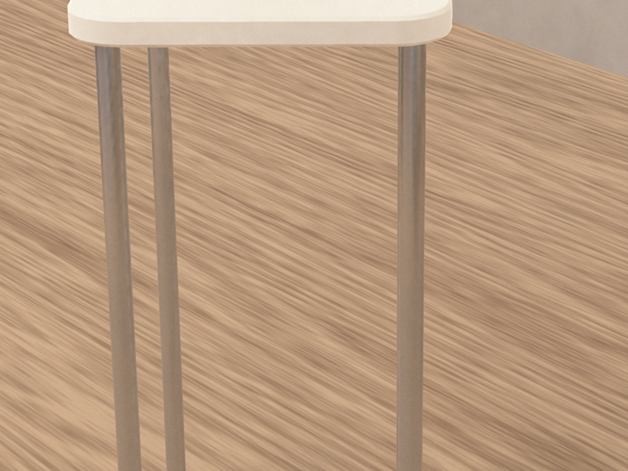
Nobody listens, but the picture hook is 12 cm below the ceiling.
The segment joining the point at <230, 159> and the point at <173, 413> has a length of 33.9 cm.
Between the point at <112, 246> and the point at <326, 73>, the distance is 60.6 cm.
